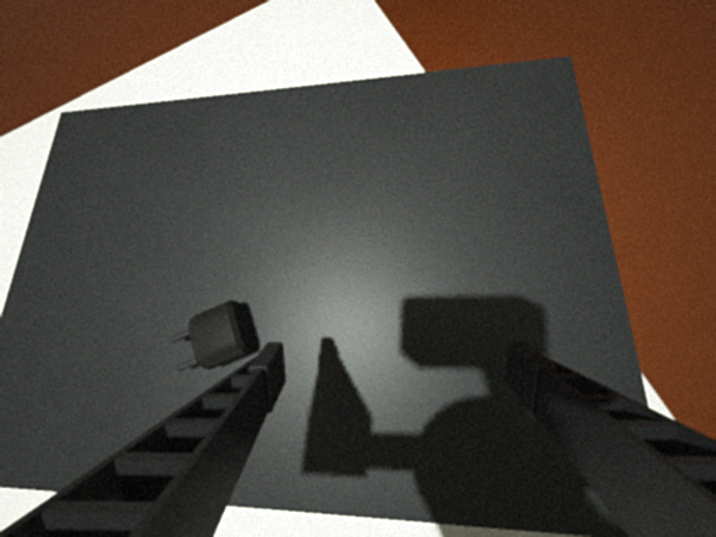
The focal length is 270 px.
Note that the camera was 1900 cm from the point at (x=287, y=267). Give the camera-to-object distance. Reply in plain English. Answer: That 1900 cm doesn't fit this picture. I'd estimate 19.2 cm.
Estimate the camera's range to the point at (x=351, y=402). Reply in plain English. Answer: I'd estimate 16.7 cm.
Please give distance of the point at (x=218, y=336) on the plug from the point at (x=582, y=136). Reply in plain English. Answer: approx 27.5 cm
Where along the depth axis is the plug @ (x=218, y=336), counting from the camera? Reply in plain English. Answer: I'd say 16.4 cm.
